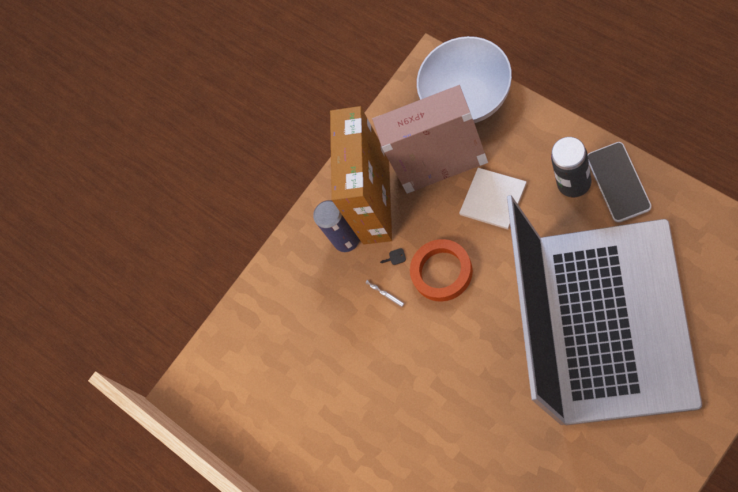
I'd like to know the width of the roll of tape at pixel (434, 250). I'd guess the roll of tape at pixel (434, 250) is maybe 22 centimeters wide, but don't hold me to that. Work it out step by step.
Depth ≈ 196.6 cm
Edge pixels: (413, 284), (468, 256)
Apparent size = √((468 − 413)² + (284 − 256)²) = 62 px
Focal length ≈ 1100 px
Physical size = depth × apparent size ÷ focal length = 196.6 × 62 ÷ 1100 = 11.1 cm
